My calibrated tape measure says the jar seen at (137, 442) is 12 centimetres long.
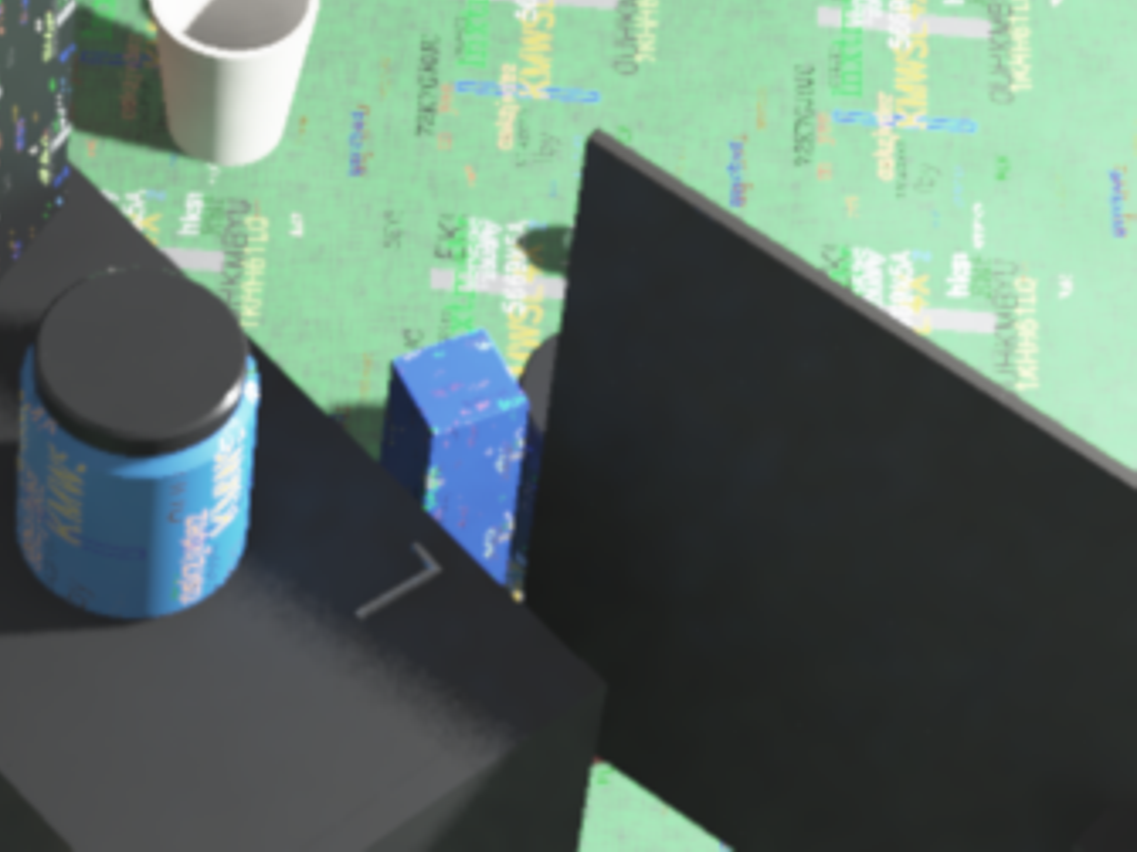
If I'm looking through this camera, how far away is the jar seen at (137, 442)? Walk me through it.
True size = 12.0 cm (your figure)
Edges: (131, 616), (143, 270)
Apparent size = √((143 − 131)² + (616 − 270)²) = 346 px
Focal length ≈ 6370 px
Depth = focal length × true size ÷ apparent size = 6370 × 12.0 ÷ 346 = 220.9 cm
